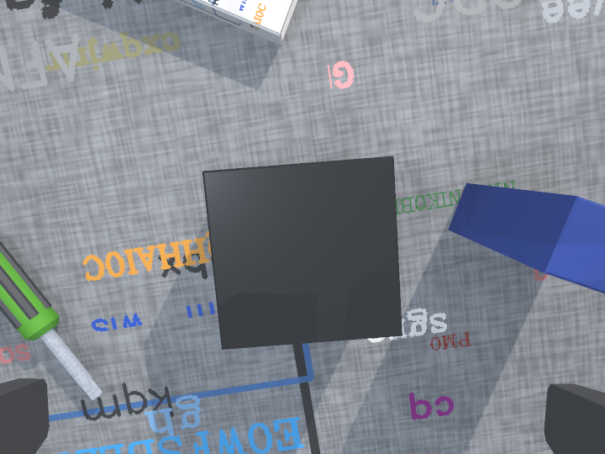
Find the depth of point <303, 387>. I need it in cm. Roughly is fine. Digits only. 25
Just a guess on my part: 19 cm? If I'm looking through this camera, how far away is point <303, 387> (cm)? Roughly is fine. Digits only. 25
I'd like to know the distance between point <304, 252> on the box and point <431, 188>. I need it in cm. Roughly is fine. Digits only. 10
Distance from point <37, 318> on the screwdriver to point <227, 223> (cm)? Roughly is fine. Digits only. 13
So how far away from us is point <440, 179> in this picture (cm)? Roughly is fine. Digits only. 23
